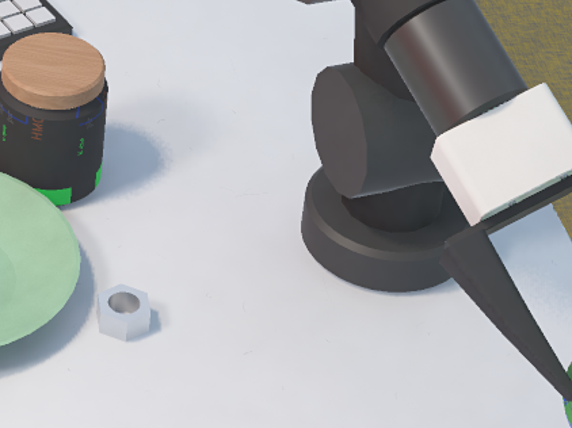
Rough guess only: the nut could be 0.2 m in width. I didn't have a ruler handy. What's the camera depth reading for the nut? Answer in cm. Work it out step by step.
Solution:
Actual size ≈ 3.4 cm
Edge pixels: (96, 312), (149, 312)
Size in the image = 149 − 96 = 53 px
Focal length ≈ 2710 px
Depth = focal length × actual size / size in the image = 2710 × 3.4 / 53 = 173.8 cm
